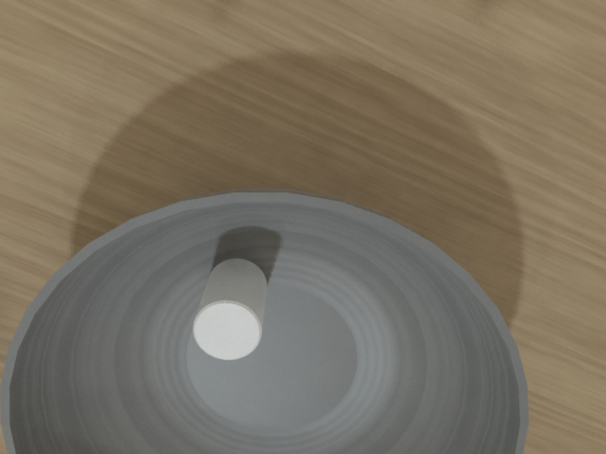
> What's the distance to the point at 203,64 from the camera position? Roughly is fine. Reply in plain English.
Relative to the camera, the point at 203,64 sits at a depth of 20 centimeters.
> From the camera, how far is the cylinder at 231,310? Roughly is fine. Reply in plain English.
The distance between the lens and the cylinder at 231,310 is 19 centimeters.
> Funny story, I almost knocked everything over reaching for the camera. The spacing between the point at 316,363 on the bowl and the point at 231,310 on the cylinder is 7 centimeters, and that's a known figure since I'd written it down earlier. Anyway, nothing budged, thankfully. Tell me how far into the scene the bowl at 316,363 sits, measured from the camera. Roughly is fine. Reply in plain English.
Relative to the camera, the bowl at 316,363 sits at a depth of 25 centimeters.
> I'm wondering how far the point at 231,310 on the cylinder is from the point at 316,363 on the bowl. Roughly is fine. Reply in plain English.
Measured point to point, the point at 316,363 on the bowl and the point at 231,310 on the cylinder are 7 centimeters apart.
